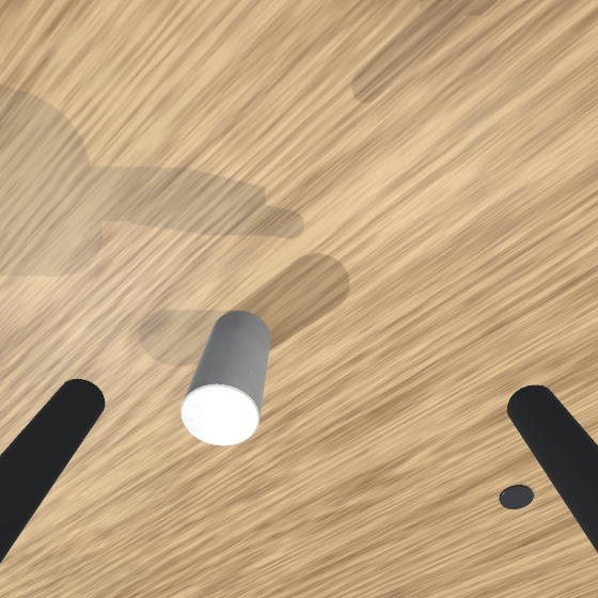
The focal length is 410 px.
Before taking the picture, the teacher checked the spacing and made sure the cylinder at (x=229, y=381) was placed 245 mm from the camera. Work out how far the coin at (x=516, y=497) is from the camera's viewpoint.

409 mm

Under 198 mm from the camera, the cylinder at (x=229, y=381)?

No

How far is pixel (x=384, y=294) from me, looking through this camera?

318 mm

